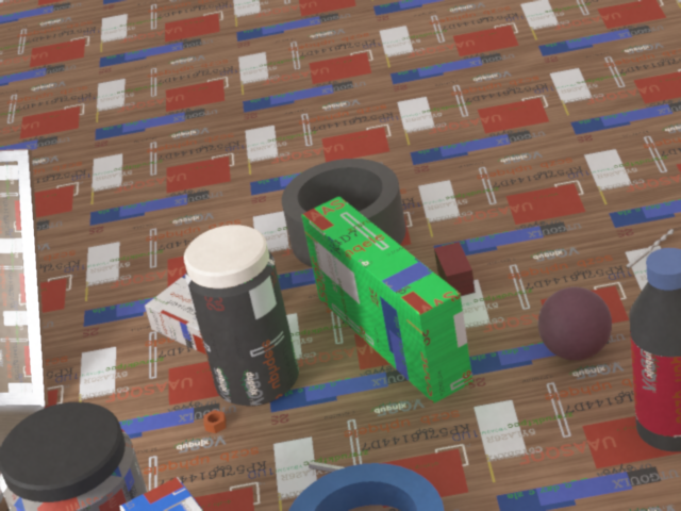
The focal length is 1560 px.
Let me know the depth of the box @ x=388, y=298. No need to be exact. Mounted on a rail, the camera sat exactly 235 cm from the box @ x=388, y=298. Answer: Relative to the camera, the box @ x=388, y=298 sits at a depth of 235 cm.
